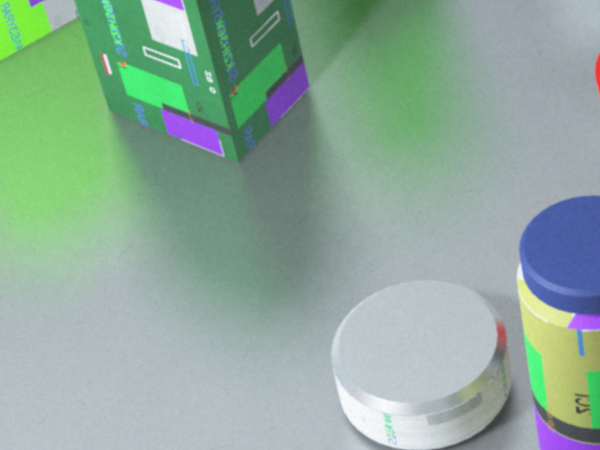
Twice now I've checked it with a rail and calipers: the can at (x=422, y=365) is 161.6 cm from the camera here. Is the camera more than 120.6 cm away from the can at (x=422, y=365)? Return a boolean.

True

